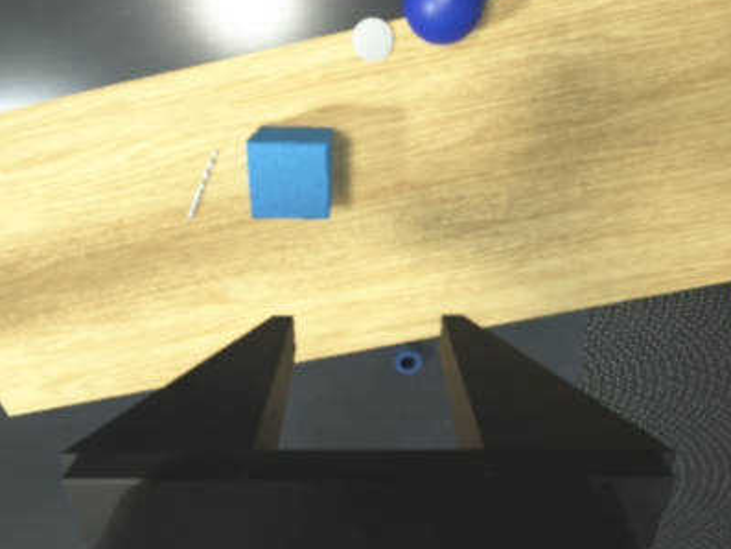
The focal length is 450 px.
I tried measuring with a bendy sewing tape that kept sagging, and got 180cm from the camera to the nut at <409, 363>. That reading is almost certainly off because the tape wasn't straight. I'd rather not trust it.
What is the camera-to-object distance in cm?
around 36.2 centimeters
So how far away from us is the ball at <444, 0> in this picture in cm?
around 20.1 centimeters
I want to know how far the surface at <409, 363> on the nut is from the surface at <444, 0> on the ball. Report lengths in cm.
around 25.5 centimeters
